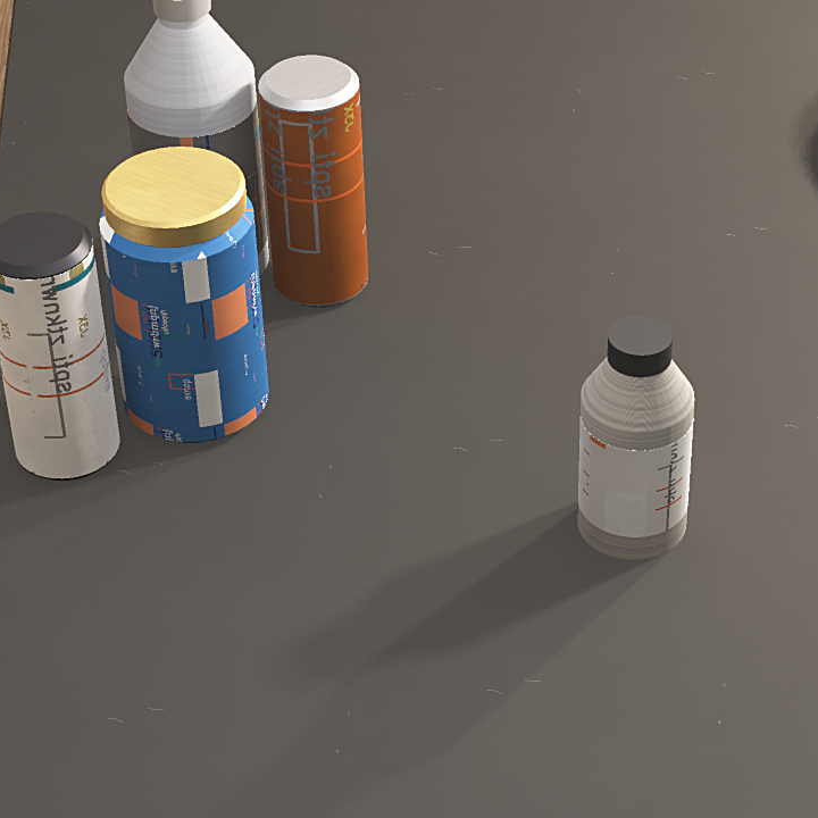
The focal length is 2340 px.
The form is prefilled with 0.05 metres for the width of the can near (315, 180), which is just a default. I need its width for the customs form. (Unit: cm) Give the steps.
Distance: about 125.3 cm
Endpoints: (265, 185), (363, 177)
Size in the image = sqrt((363 - 265)^2 + (185 - 177)^2) = 98 px
Actual size = distance * size in the image / focal length = 125.3 * 98 / 2340 = 5.2 cm
